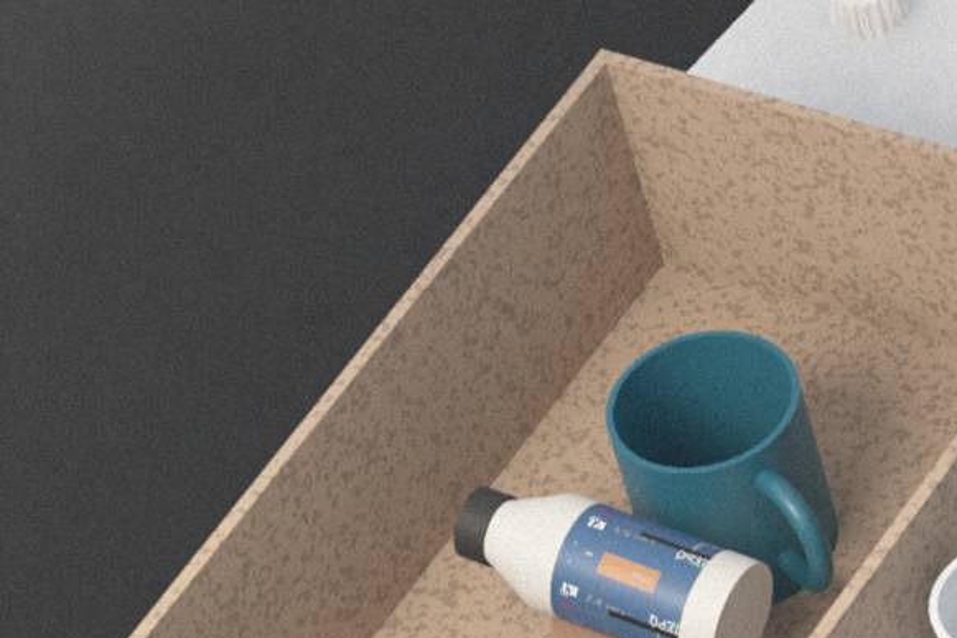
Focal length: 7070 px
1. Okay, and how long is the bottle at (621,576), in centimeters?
approximately 13 centimeters
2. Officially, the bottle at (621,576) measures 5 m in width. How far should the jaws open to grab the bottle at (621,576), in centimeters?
It looks closer to 5 centimeters, so I'd double-check that 5 m.
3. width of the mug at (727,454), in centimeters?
approximately 8 centimeters
